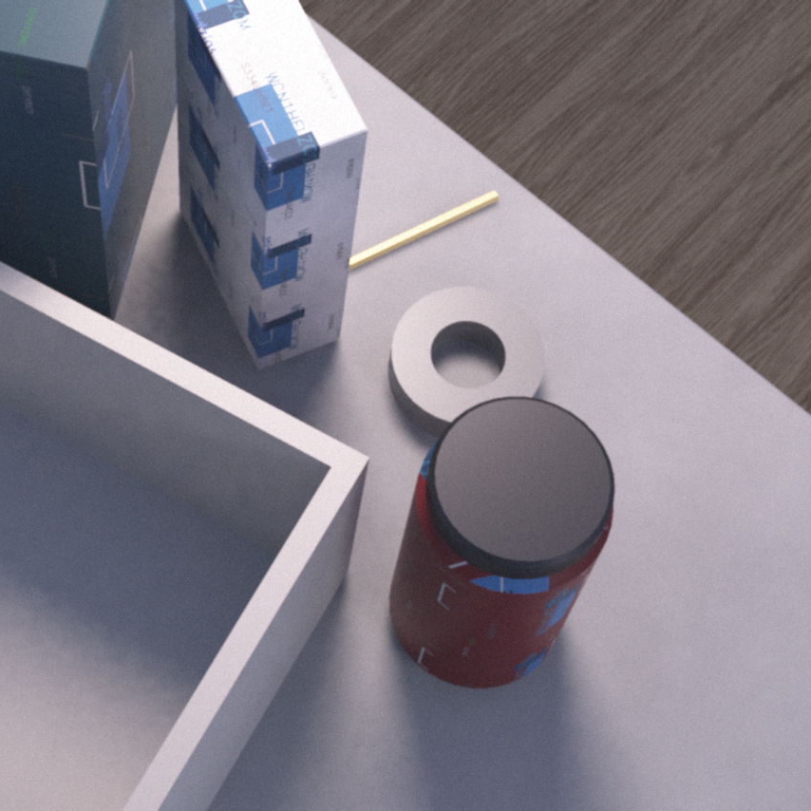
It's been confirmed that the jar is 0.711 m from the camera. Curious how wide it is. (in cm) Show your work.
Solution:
Depth ~ 71.1 cm (as stated)
Edges: (412, 498), (583, 585)
Apparent size = sqrt((583 - 412)**2 + (585 - 498)**2) = 192 px
Focal length ~ 2010 px
Actual size = depth * apparent size / focal length = 71.1 * 192 / 2010 = 6.8 cm
